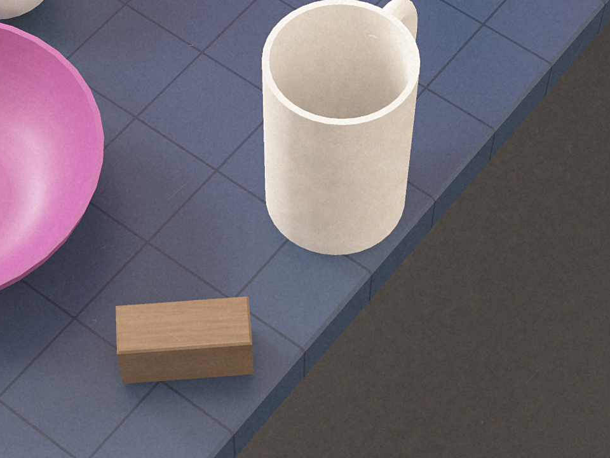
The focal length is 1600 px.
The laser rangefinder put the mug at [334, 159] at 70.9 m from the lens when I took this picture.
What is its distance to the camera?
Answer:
It looks closer to 70.9 cm, so I'd double-check that 70.9 m.
